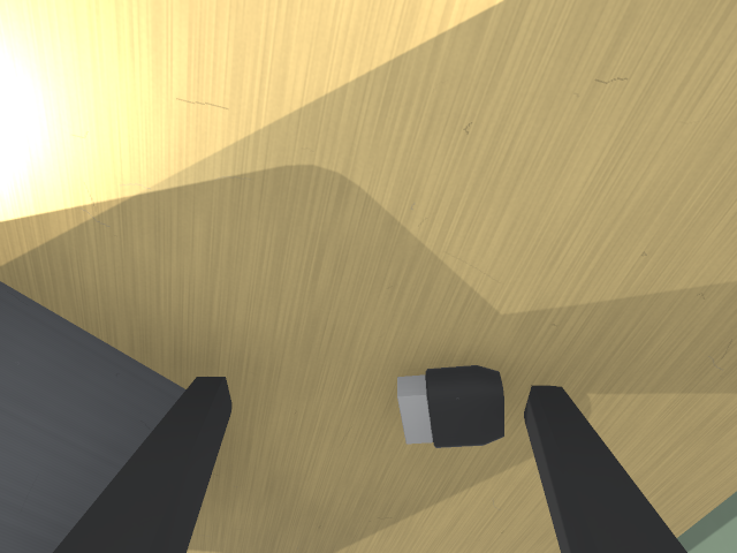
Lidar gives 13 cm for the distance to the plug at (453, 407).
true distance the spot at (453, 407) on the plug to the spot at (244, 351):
6 cm
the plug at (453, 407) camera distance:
13 cm
